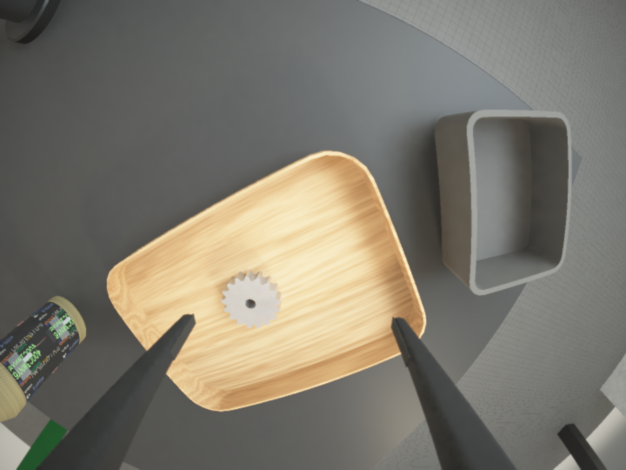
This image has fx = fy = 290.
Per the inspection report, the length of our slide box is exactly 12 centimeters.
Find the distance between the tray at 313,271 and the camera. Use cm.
23.6 centimeters

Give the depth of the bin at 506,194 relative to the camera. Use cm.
21.9 centimeters

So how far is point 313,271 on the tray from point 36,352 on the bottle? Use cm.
28.8 centimeters

